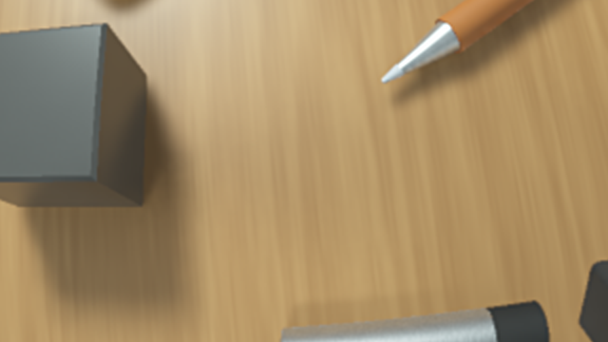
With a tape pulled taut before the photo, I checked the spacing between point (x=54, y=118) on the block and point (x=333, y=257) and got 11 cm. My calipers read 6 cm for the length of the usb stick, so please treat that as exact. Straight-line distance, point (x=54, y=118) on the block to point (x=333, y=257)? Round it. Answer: 11 cm
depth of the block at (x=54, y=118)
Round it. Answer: 19 cm
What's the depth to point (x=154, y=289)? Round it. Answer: 23 cm
